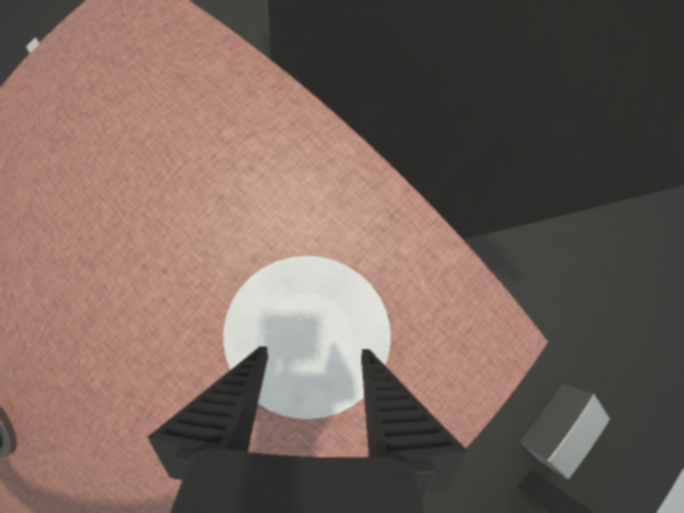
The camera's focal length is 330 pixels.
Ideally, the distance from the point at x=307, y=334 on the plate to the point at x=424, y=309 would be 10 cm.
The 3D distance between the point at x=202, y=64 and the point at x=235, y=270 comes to 26 cm.
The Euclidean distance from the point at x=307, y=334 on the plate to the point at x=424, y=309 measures 13 cm.
